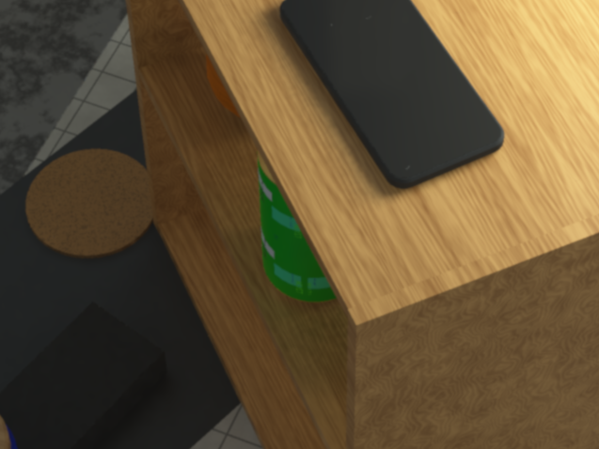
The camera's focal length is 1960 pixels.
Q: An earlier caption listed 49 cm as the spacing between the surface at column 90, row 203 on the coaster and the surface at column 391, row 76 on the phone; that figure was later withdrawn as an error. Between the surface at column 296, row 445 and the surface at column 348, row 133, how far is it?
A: Approximately 37.4 cm.
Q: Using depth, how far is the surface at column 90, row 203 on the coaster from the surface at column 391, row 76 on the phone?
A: Approximately 48.2 cm.
